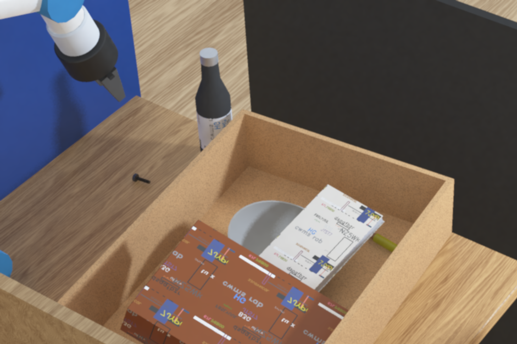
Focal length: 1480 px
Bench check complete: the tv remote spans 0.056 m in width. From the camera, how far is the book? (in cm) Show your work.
Real size ≈ 16.6 cm
Edge pixels: (289, 274), (356, 201)
Size in pixels = sqrt((356 - 289)^2 + (274 - 201)^2) = 99 px
Distance from the camera = focal length * real size / size in pixels = 1480 * 16.6 / 99 = 248.2 cm
